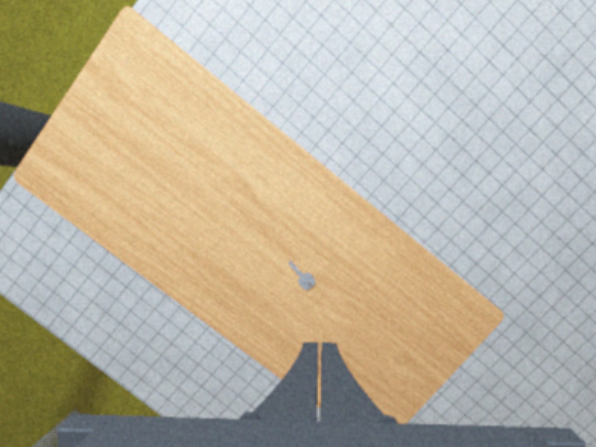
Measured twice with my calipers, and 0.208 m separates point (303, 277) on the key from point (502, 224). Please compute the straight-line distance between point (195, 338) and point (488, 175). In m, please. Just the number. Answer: 0.345
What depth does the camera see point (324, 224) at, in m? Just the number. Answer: 0.317
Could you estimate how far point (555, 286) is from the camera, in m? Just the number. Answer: 0.307
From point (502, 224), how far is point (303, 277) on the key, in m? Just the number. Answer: 0.208
